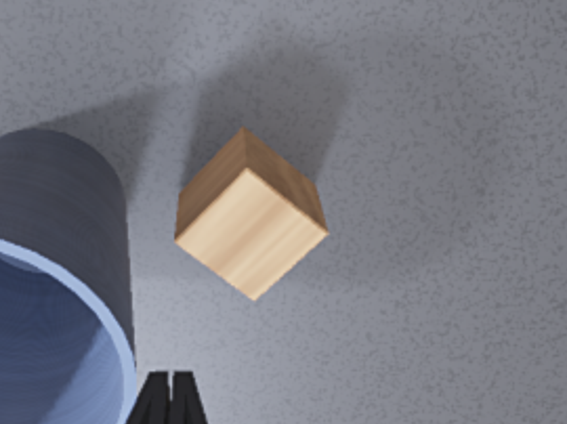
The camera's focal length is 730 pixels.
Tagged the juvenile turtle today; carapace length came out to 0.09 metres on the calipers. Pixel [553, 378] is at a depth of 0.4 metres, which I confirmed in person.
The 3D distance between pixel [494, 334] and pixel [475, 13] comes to 0.16 metres.
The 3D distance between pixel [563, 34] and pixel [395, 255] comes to 0.12 metres.
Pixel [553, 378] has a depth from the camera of 0.4 metres.
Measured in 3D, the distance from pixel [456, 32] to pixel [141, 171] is 0.15 metres.
